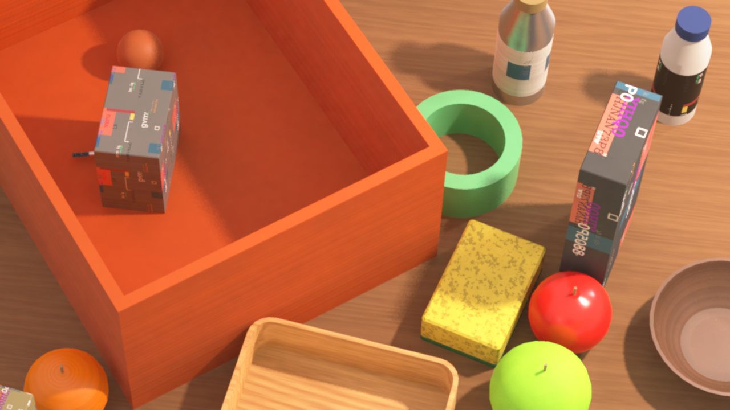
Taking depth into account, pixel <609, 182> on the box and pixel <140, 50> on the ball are 48 centimeters apart.
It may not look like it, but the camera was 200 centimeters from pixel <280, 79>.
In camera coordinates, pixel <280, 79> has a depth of 200 centimeters.
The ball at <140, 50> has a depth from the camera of 196 centimeters.
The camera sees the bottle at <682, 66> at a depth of 191 centimeters.
